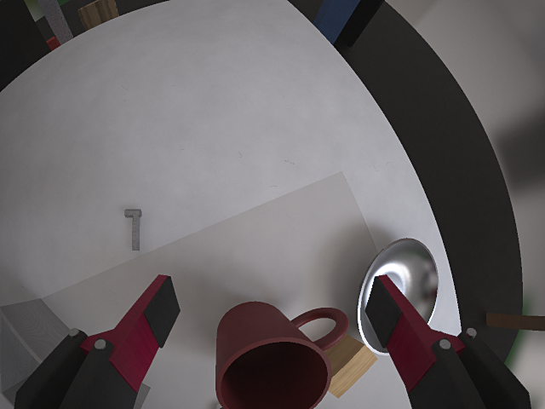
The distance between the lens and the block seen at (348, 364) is 16.1 cm.
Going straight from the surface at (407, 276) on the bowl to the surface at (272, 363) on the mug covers 19.5 cm.
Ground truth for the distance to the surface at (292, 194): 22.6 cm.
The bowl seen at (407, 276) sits 23.5 cm from the camera.
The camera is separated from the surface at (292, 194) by 22.6 cm.
